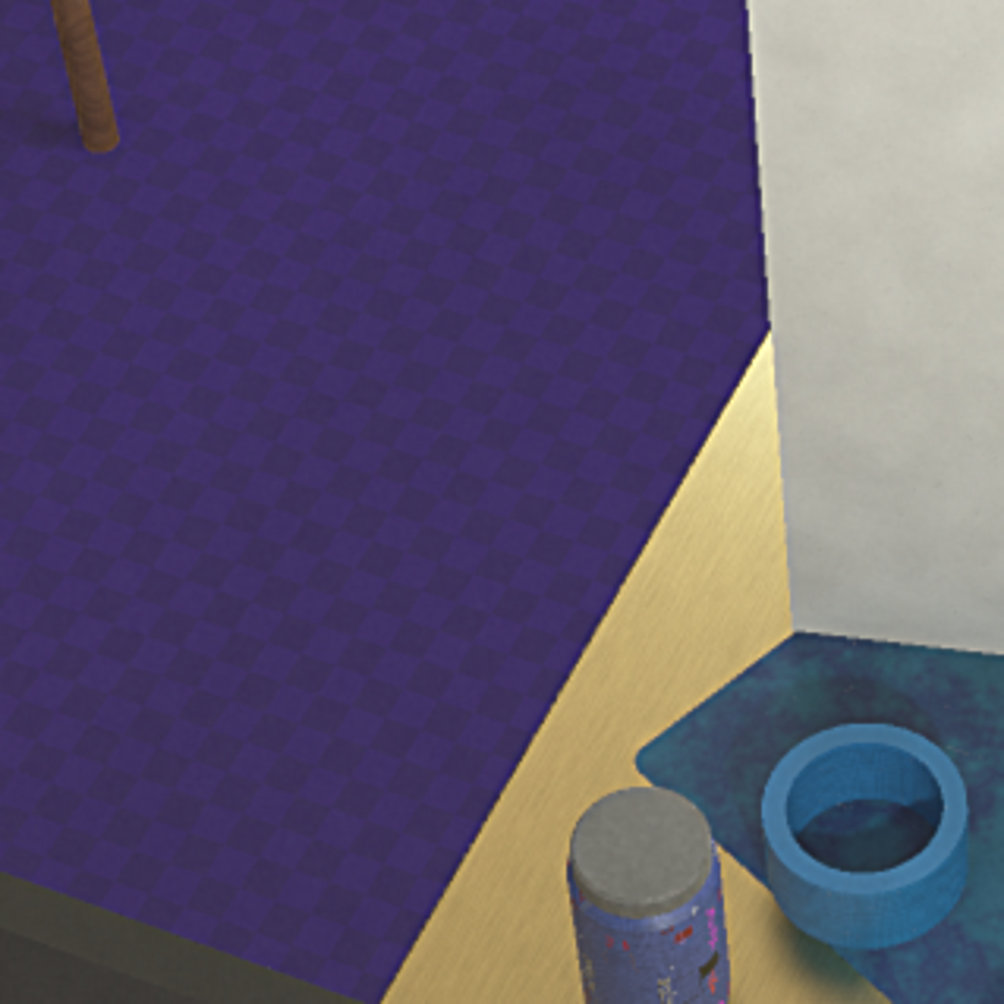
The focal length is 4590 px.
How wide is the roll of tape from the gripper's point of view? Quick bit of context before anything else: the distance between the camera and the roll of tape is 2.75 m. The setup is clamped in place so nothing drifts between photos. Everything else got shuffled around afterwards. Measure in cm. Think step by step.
Depth ≈ 275.0 cm, as given
Edge pixels: (766, 837), (964, 837)
Span in pixels = 964 - 766 = 198 px
Physical span = depth × span in pixels / focal length = 275.0 × 198 / 4590 = 11.9 cm
